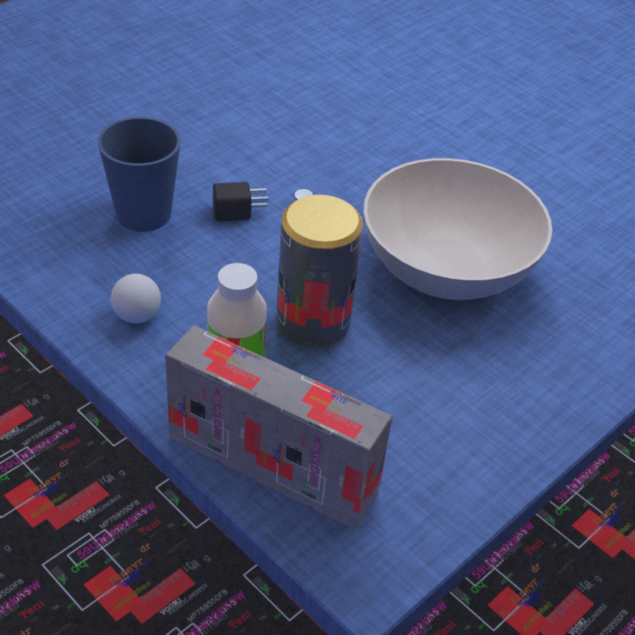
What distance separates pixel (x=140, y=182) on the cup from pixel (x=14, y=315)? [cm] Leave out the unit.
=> 16.3
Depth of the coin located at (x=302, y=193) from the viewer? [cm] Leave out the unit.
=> 107.3
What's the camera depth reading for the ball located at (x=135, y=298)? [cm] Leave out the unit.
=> 90.4
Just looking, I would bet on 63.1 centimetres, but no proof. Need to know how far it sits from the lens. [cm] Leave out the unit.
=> 90.4
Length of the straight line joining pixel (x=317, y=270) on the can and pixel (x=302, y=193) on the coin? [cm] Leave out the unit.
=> 23.2
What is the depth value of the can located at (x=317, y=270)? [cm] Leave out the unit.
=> 85.8
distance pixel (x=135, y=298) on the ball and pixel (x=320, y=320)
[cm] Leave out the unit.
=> 15.7
